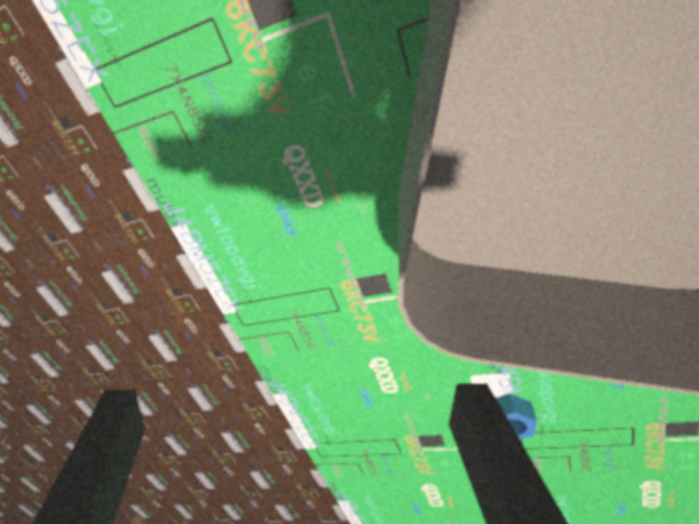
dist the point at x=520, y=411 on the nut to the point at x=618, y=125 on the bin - 212 millimetres
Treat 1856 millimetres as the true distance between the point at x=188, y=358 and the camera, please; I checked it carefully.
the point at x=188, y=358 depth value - 1856 millimetres
